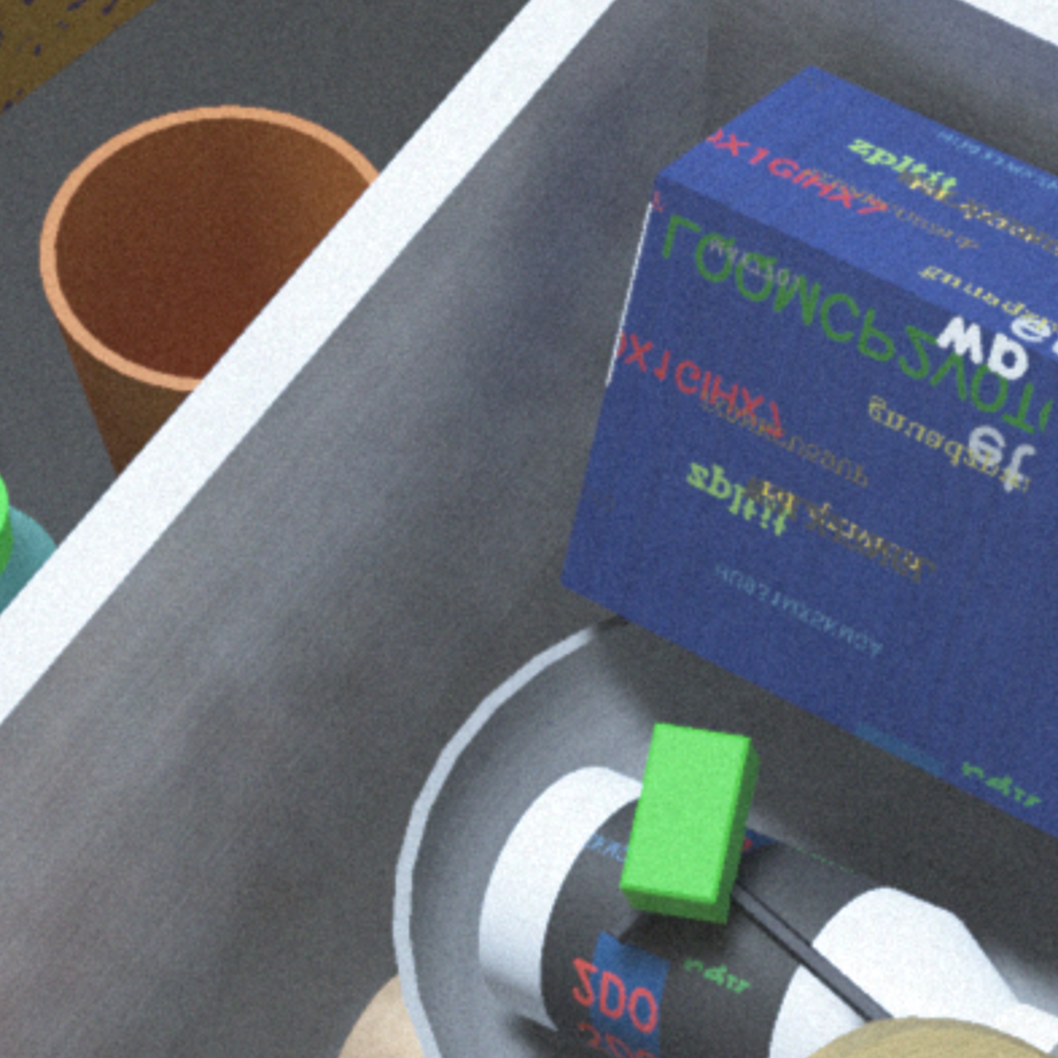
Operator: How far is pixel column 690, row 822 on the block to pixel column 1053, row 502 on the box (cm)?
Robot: Approximately 9 centimetres.
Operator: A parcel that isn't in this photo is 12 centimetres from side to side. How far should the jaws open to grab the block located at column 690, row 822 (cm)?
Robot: Approximately 2 centimetres.
